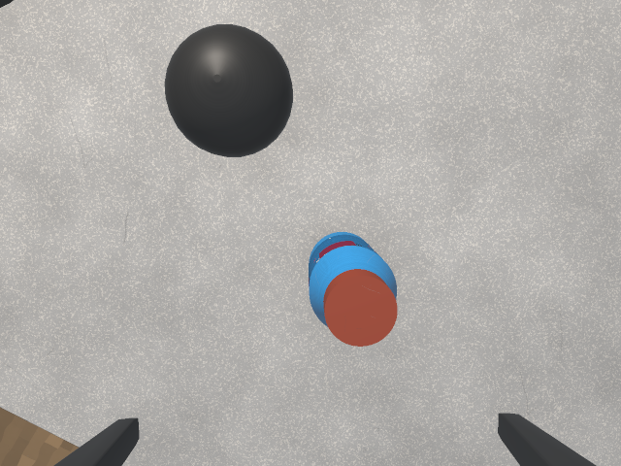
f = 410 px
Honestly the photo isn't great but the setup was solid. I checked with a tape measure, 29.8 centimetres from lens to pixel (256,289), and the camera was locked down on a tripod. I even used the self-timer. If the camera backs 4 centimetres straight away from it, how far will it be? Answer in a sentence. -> That comes to 33.8 centimetres.
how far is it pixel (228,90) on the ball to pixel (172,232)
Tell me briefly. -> Straight line: 12.3 centimetres.
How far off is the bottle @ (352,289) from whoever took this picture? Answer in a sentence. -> That's 18.7 centimetres.
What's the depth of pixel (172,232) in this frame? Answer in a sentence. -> It's 29.3 centimetres away.
